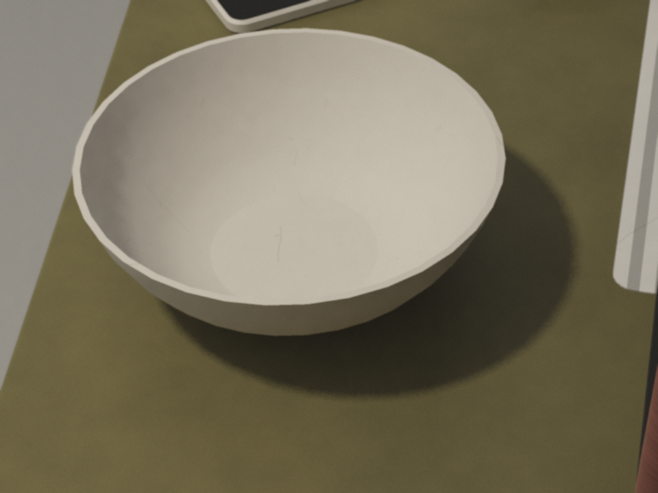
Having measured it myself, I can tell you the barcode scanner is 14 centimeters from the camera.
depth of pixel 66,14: 217.9 centimeters
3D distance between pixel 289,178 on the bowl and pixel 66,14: 157.1 centimeters
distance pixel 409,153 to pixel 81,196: 15.4 centimeters
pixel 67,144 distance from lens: 195.8 centimeters
